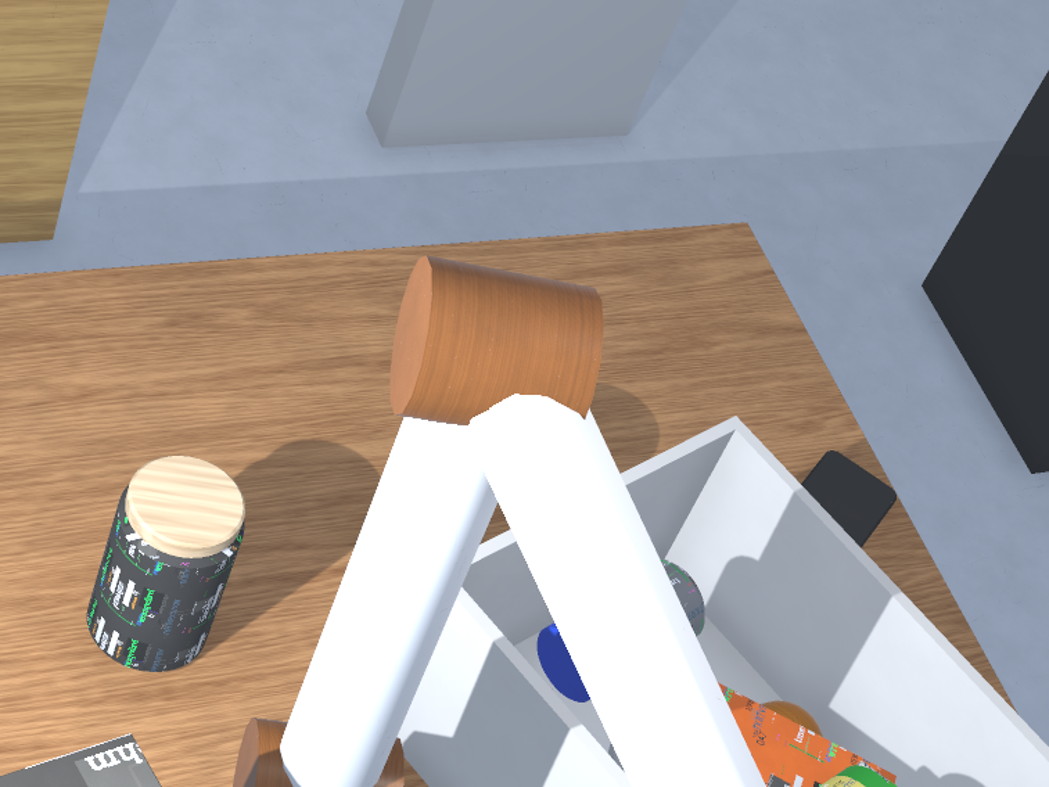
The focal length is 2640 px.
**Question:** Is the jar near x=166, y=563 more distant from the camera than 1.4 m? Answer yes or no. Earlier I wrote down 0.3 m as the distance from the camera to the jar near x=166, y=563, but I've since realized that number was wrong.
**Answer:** Yes.

